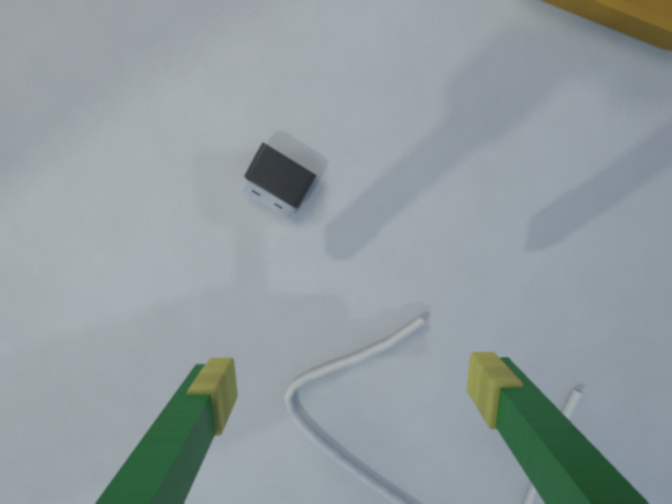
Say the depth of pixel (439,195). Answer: 0.16 m
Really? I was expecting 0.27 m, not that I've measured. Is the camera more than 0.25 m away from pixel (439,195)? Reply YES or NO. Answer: NO
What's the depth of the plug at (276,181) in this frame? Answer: 0.146 m
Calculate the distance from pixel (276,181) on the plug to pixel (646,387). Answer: 0.249 m
